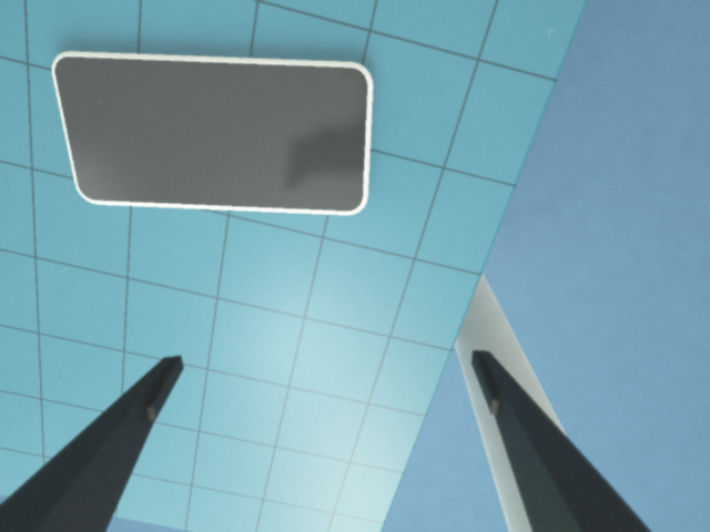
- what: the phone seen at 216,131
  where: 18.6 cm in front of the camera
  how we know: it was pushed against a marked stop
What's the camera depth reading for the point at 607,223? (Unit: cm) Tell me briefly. 86.3 cm from the camera.
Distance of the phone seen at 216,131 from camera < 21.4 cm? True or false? True.
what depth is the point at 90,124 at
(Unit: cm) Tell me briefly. It's 18.7 cm away.
